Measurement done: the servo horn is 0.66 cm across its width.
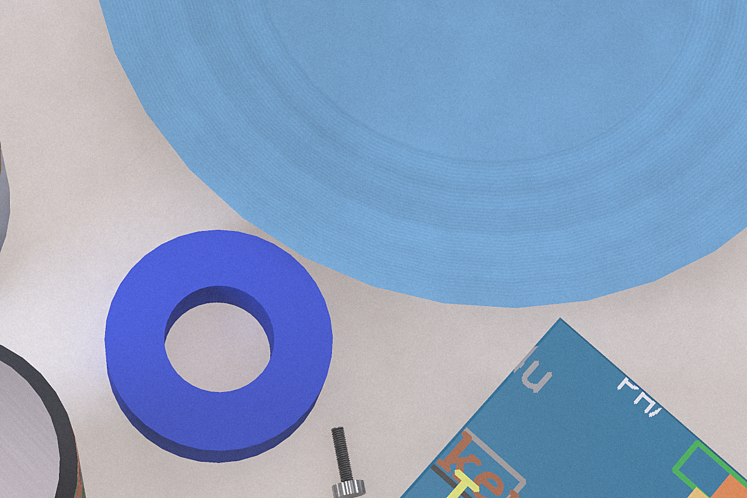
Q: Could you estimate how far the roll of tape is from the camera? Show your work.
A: Real size: about 6.6 cm
Edge pixels: (105, 356), (332, 336)
Size in pixels = sqrt((332 - 105)^2 + (356 - 336)^2) = 228 px
Focal length: about 1960 px
Depth = focal length * real size / size in pixels = 1960 * 6.6 / 228 = 56.7 cm
